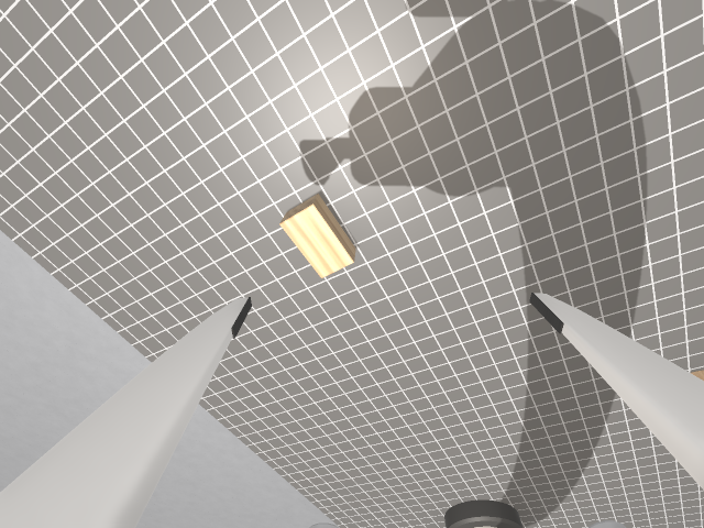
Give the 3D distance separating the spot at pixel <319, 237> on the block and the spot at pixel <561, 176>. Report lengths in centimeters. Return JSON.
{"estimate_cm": 14.8}

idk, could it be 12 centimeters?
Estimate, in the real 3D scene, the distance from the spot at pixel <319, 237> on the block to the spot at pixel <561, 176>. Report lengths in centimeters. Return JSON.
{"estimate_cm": 14.8}

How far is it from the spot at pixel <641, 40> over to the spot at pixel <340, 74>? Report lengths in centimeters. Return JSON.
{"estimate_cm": 14.7}

